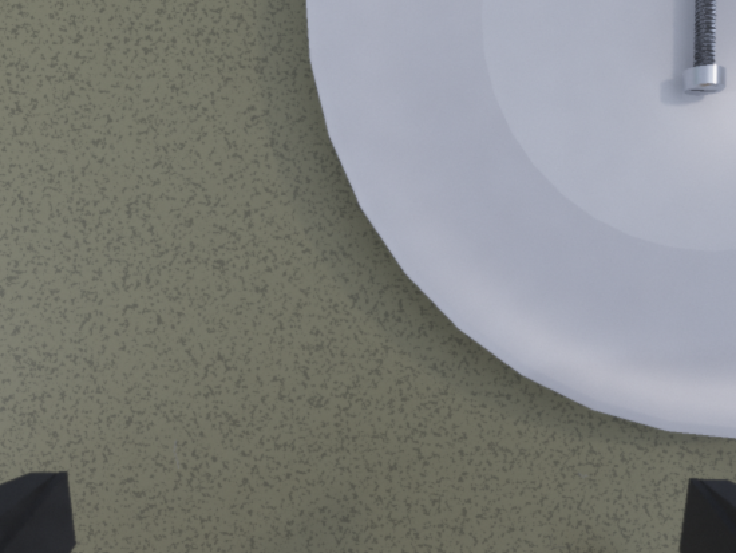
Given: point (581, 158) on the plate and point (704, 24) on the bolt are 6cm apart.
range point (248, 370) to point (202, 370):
1.6cm
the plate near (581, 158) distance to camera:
23.8cm
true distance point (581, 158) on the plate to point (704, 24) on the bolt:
6cm
